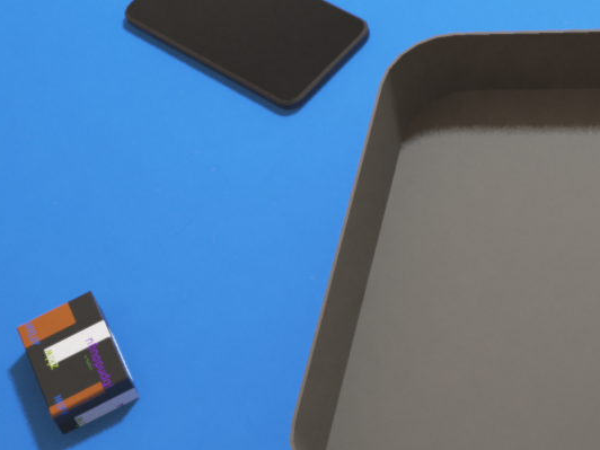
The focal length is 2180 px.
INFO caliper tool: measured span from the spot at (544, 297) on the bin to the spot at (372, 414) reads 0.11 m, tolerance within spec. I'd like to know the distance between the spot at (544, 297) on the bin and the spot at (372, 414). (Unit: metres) 0.11 m
